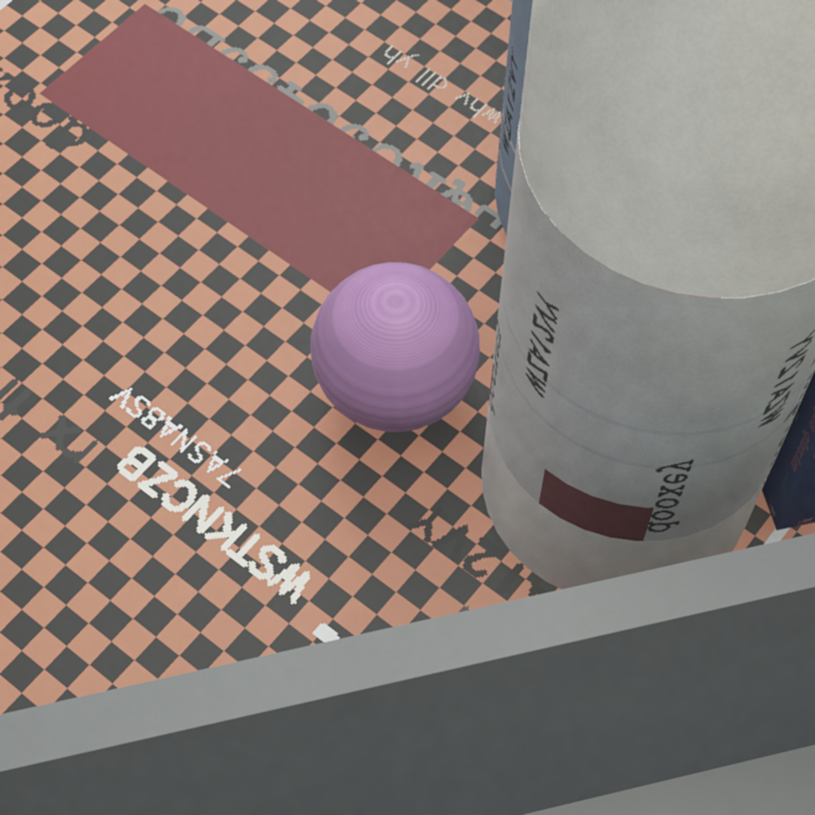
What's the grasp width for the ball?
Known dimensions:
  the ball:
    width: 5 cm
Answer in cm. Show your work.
True size: about 5.0 cm (as stated)
So the width is 5.0 cm.
